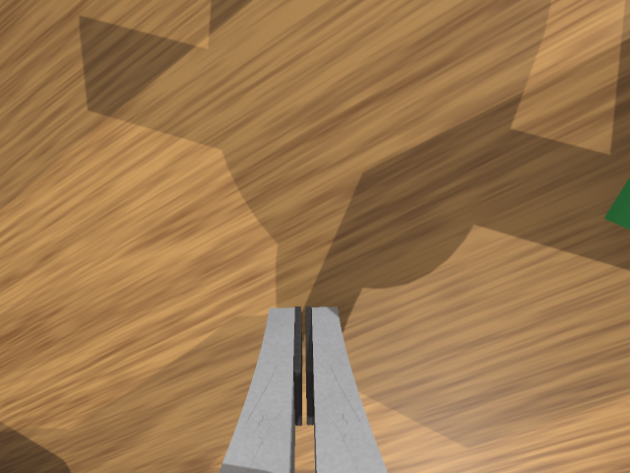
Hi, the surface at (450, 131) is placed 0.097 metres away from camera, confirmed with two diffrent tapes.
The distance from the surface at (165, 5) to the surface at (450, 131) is 0.073 metres.
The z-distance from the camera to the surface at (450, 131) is 0.097 metres.
